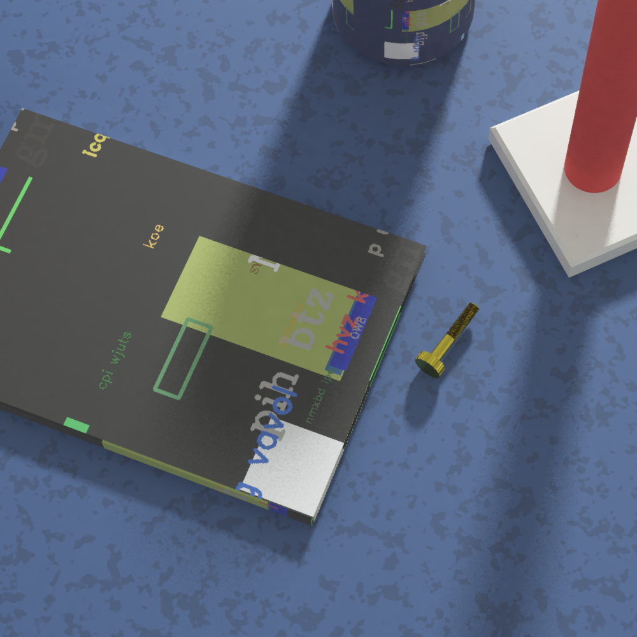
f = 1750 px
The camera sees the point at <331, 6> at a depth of 92 cm.
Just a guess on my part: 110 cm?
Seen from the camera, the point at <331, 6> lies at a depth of 92 cm.
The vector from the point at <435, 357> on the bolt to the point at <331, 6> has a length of 21 cm.
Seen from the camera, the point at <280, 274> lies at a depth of 85 cm.
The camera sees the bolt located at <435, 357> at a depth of 82 cm.
